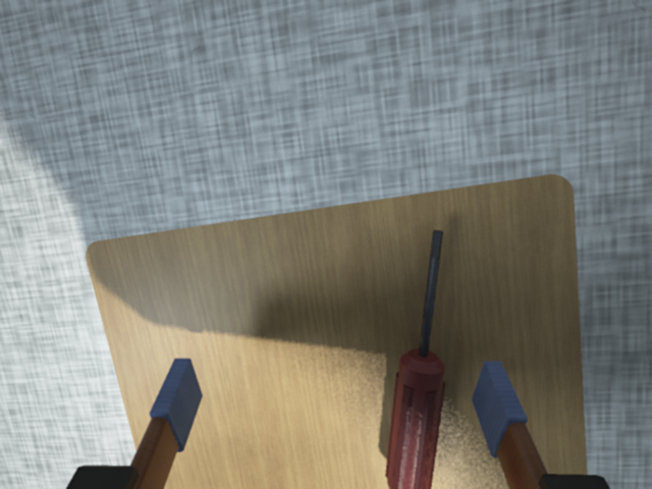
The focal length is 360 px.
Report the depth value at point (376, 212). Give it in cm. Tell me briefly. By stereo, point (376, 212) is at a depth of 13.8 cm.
13.8 cm, going by the figure you gave.

